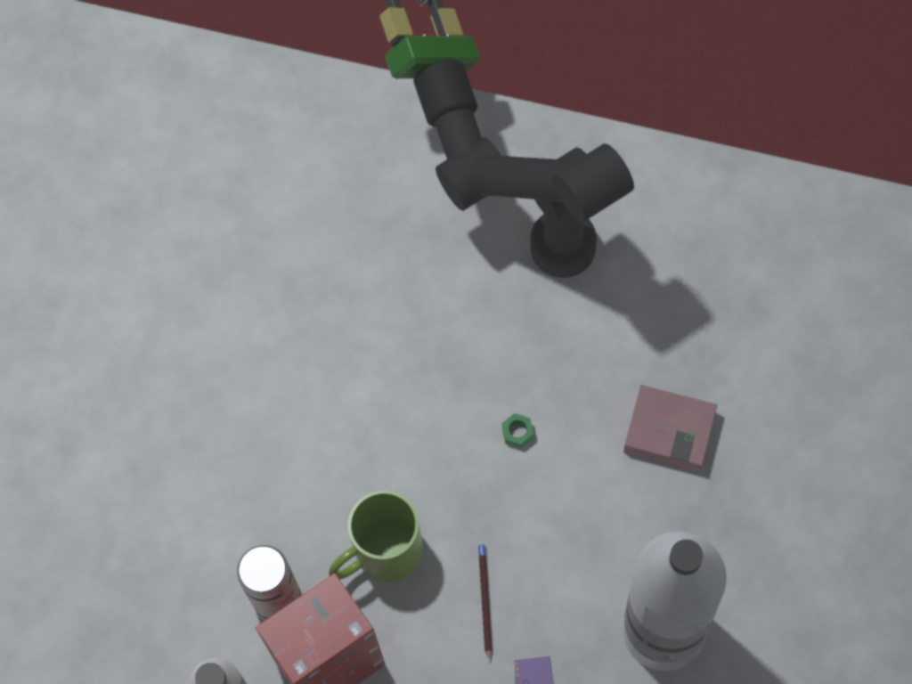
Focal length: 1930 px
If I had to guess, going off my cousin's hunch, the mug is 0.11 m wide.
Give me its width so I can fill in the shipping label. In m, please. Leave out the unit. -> 0.08
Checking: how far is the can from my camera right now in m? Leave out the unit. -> 1.95
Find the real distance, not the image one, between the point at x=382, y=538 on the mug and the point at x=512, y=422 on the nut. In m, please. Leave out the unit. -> 0.19
